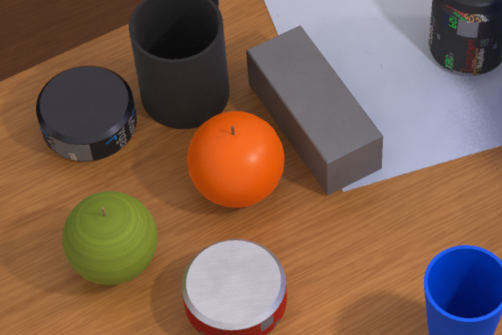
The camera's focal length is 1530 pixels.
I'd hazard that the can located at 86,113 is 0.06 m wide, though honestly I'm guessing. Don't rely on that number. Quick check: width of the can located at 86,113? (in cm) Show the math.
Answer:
Distance from the camera ~ 133.6 cm
Edge pixels: (38, 122), (134, 104)
Apparent size = sqrt((134 - 38)**2 + (122 - 104)**2) = 98 px
Physical size = distance from the camera * apparent size / focal length = 133.6 * 98 / 1530 = 8.6 cm
